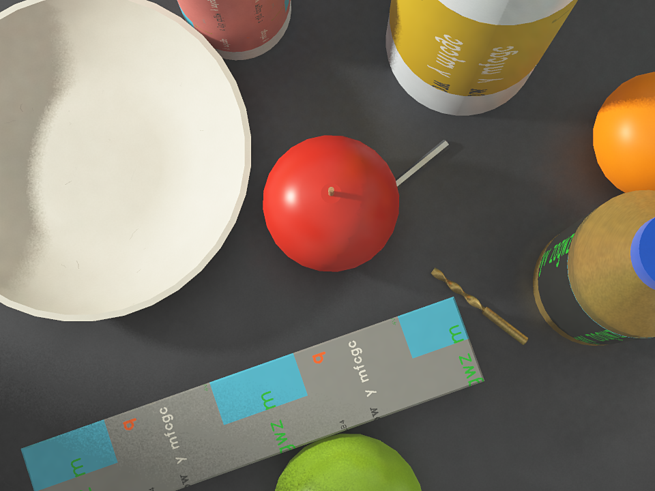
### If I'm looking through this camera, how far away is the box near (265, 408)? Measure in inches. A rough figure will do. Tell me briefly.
Approximately 21 inches.

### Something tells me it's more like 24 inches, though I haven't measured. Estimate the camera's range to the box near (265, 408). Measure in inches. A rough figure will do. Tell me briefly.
Somewhere near 21 inches.

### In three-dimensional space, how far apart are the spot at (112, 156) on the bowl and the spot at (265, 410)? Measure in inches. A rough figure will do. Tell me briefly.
Around 6 inches, point to point.

